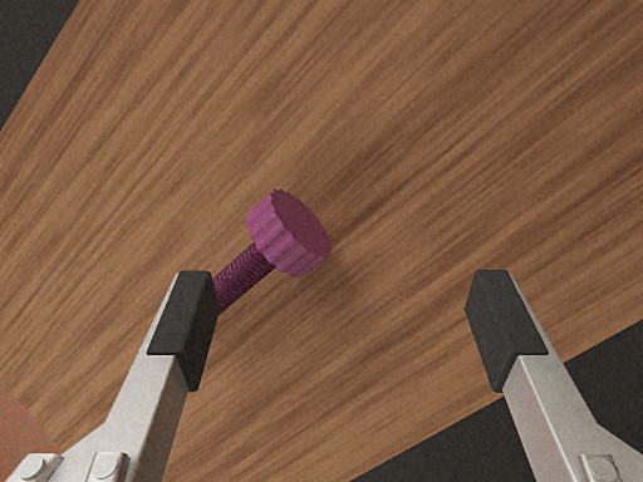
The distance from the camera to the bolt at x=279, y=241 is 208 mm.
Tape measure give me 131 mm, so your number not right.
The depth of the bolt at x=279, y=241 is 131 mm.
